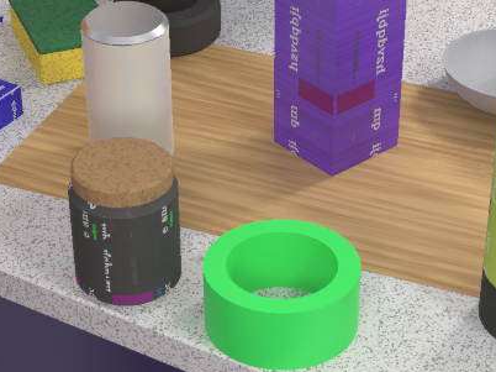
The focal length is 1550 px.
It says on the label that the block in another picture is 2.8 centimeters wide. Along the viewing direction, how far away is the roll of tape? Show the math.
True size ≈ 10.3 cm
Edges: (204, 294), (359, 294)
Size in the image = 359 - 204 = 155 px
Distance from the camera = focal length × true size / size in the image = 1550 × 10.3 / 155 = 103.0 cm
